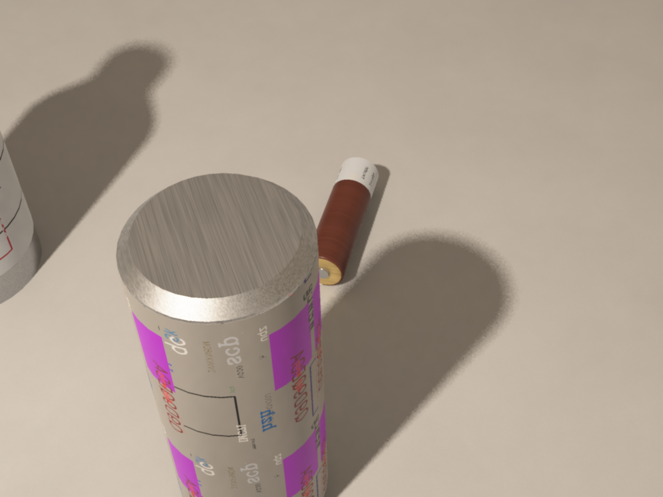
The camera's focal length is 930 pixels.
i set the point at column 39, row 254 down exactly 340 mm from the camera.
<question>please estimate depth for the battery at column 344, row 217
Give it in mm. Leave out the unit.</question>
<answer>332</answer>
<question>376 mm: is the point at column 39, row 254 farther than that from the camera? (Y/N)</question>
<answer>N</answer>
